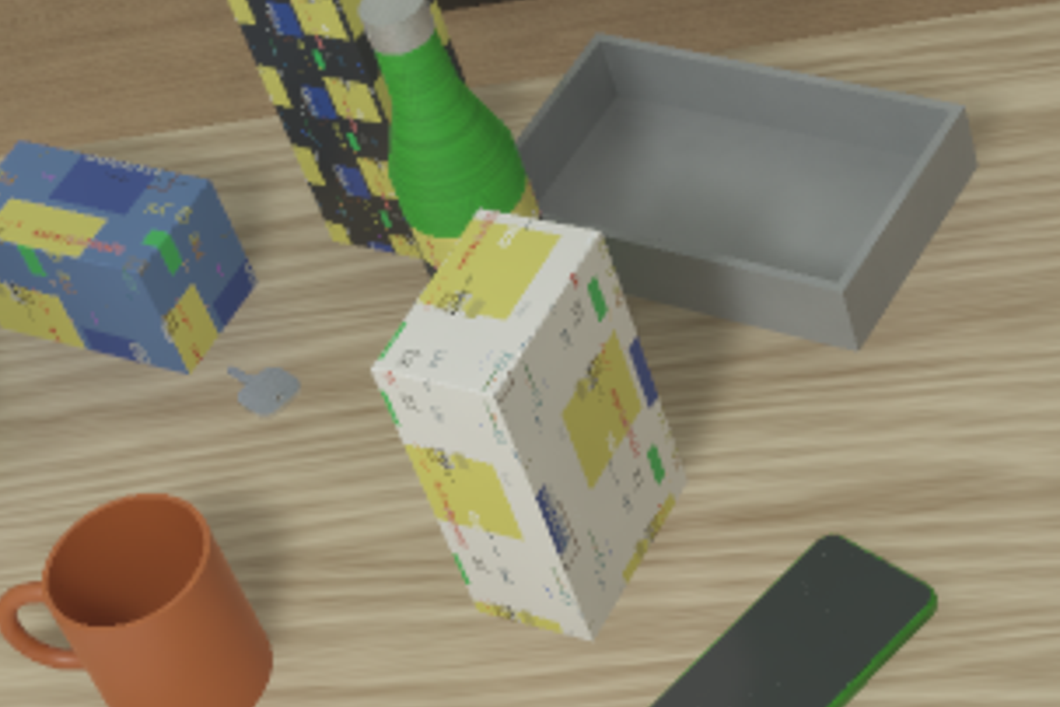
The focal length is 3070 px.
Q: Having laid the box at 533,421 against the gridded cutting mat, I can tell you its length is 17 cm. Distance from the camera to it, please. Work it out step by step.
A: Actual size = 17.0 cm (your figure)
Edges: (462, 236), (602, 621)
Apparent size = sqrt((602 - 462)**2 + (621 - 236)**2) = 410 px
Depth = focal length * actual size / apparent size = 3070 * 17.0 / 410 = 127.3 cm
